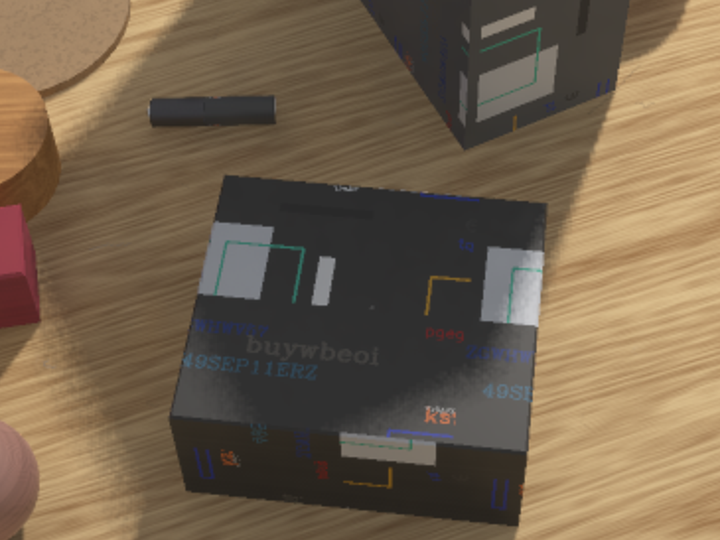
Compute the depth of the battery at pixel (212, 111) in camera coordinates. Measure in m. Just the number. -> 0.563
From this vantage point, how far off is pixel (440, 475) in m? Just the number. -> 0.458
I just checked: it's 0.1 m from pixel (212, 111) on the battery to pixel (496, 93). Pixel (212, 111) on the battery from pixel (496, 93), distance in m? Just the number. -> 0.1
